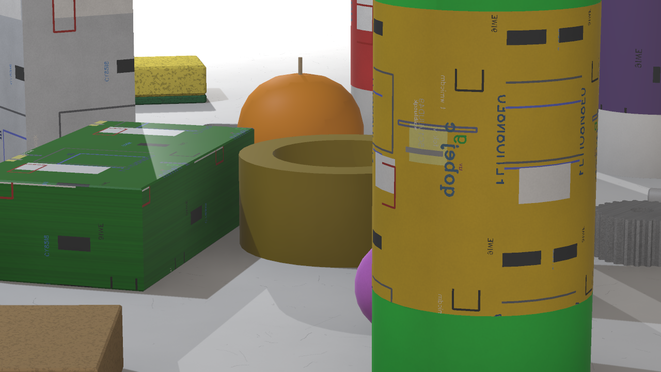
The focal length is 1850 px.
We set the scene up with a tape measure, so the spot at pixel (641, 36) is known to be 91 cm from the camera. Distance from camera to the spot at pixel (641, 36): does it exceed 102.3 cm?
no
